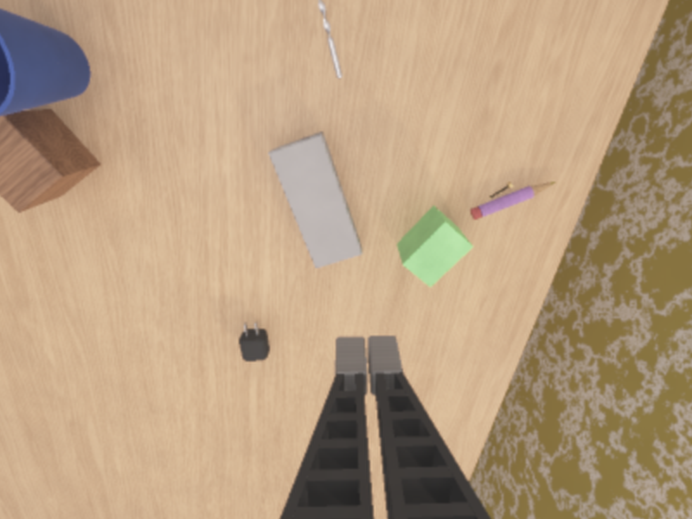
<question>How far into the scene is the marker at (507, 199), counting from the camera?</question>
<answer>15.2 inches</answer>
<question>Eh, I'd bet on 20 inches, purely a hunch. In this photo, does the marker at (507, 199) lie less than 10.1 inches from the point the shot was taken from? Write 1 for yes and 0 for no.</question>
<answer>0</answer>
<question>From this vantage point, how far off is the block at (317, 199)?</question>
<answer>14.7 inches</answer>
